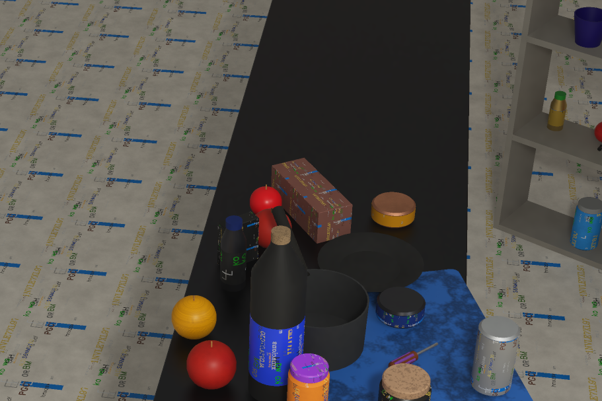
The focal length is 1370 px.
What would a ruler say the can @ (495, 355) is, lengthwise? 13 cm
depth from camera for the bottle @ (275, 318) 214 cm
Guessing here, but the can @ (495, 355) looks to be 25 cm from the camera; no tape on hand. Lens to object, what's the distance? 220 cm
